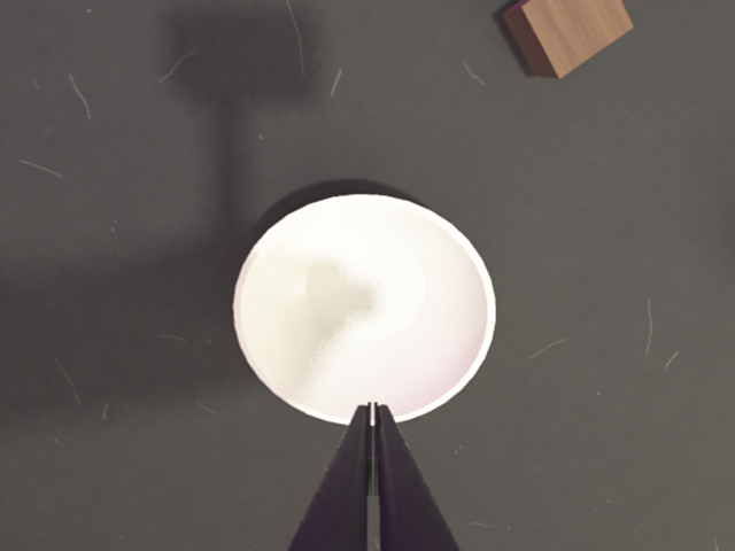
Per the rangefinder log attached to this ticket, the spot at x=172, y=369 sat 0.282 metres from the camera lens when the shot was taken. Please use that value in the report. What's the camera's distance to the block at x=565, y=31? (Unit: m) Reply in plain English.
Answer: The camera sees the block at x=565, y=31 at a depth of 0.181 metres.
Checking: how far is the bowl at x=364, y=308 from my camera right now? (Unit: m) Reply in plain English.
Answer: The distance between the lens and the bowl at x=364, y=308 is 0.259 metres.
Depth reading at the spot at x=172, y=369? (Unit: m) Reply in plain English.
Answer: The range from the camera to the spot at x=172, y=369 is 0.282 metres.
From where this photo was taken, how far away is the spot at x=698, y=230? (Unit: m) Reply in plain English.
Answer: Relative to the camera, the spot at x=698, y=230 sits at a depth of 0.243 metres.
